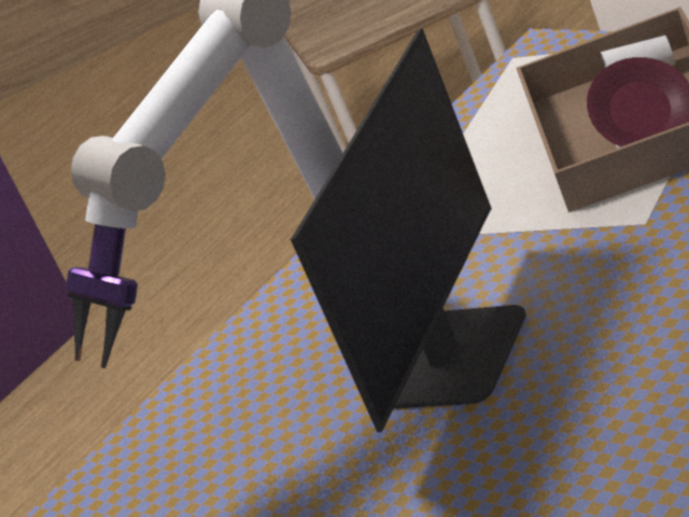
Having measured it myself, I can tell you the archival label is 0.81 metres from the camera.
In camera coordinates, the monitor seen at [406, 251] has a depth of 2.77 metres.
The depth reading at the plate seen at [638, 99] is 3.21 metres.
